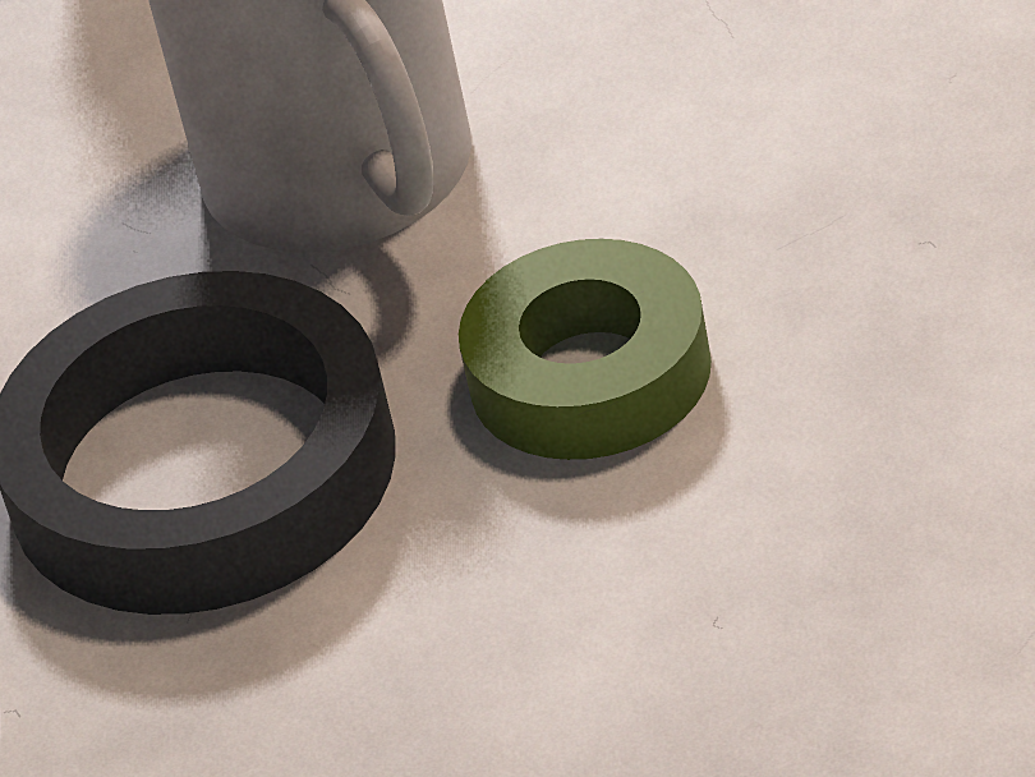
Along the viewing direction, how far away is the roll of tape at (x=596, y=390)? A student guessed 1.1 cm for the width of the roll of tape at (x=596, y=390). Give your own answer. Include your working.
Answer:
Physical size ~ 6.2 cm
Endpoints: (466, 370), (705, 328)
Size in pixels = sqrt((705 - 466)**2 + (370 - 328)**2) = 243 px
Focal length ~ 4370 px
Distance from the camera = focal length * physical size / size in pixels = 4370 * 6.2 / 243 = 111.5 cm
